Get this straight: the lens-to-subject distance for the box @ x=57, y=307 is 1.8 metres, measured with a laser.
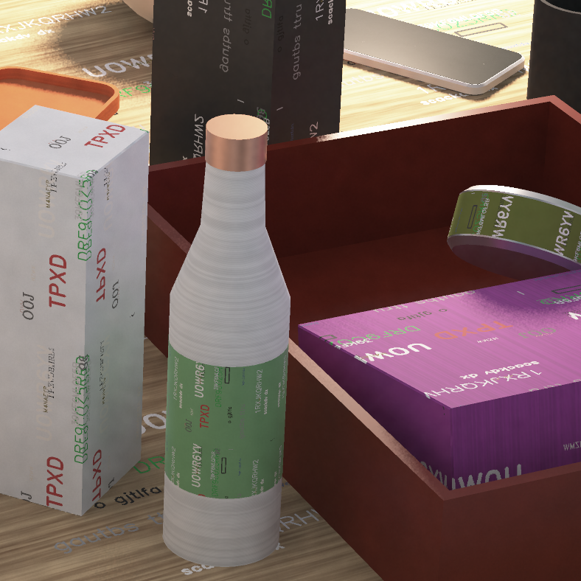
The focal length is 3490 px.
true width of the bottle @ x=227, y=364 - 0.06 metres.
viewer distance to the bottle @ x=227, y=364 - 1.75 metres.
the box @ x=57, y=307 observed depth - 1.8 metres.
